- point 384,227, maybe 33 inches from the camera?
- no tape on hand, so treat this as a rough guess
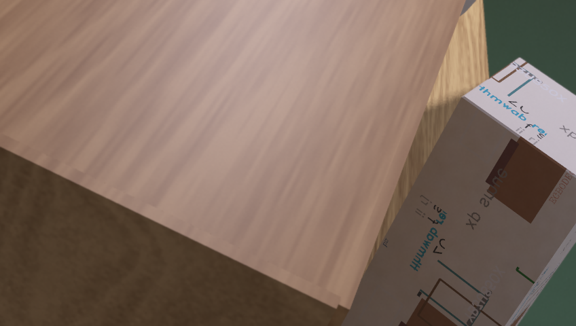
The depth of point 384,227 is 29.3 inches.
